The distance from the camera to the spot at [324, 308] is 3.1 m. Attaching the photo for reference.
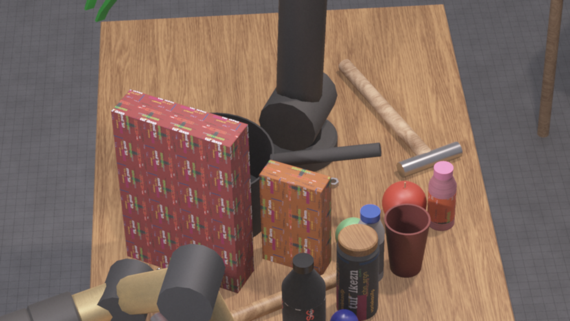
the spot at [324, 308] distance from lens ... 3.1 m
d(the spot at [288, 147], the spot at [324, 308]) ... 0.5 m
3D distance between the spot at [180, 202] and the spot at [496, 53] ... 2.5 m
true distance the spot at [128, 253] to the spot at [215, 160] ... 0.4 m
